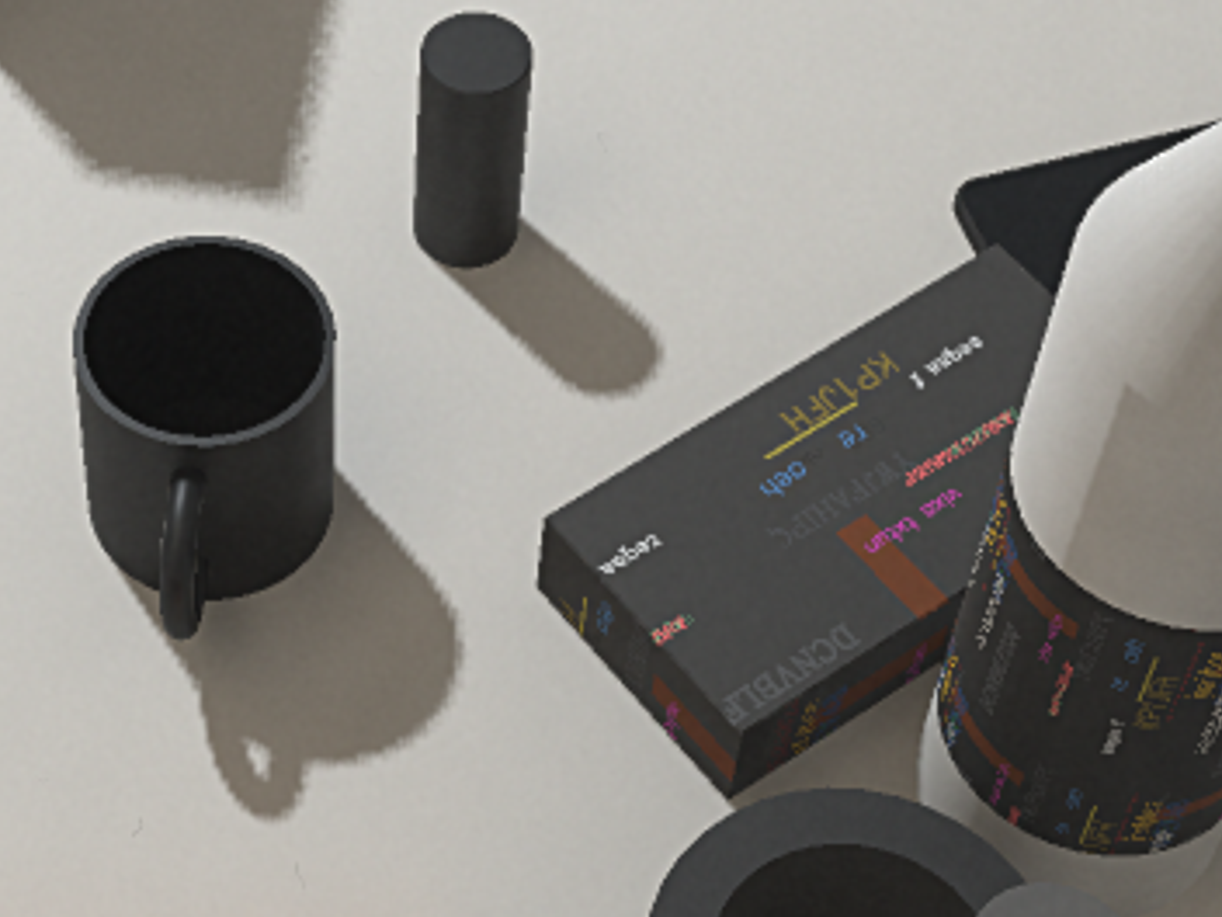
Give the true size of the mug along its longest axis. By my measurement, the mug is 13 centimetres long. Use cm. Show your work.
True size = 13.0 cm (from the question)
There's nothing to calculate: the length is 13.0 cm.
